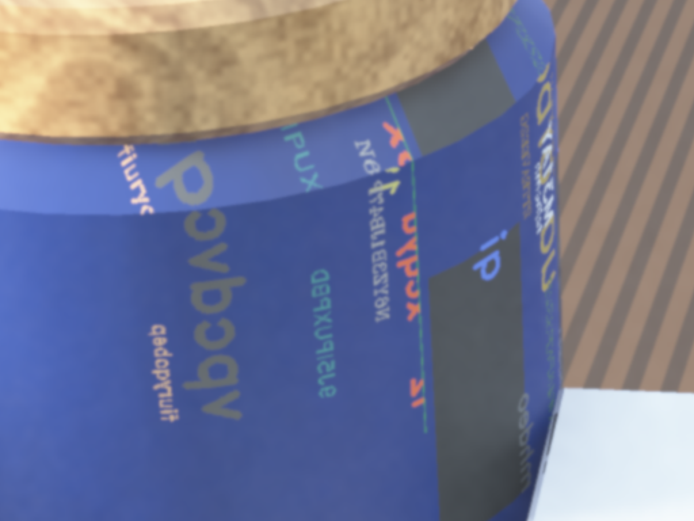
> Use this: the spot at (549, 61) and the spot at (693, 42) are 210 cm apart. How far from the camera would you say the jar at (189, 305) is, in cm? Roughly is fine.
about 30 cm
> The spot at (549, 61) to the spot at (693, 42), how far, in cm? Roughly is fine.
210 cm
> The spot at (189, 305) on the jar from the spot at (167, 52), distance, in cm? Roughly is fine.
about 3 cm
